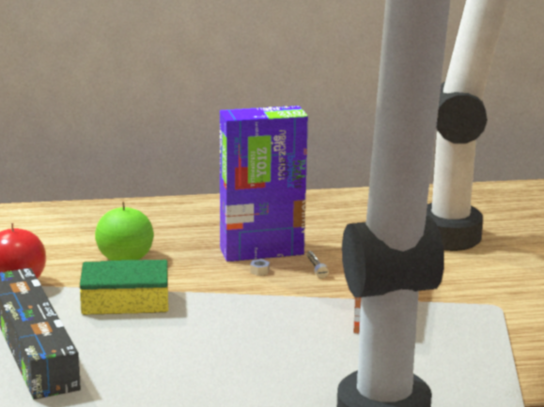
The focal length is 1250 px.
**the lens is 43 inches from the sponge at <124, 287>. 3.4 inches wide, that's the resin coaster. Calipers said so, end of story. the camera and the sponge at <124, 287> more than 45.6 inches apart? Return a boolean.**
false

